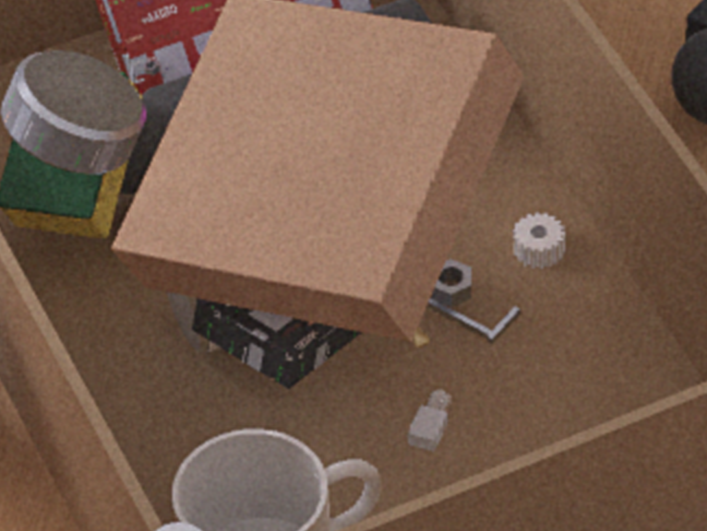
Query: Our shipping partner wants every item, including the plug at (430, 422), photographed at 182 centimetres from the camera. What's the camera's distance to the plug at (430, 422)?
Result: Around 224 centimetres.
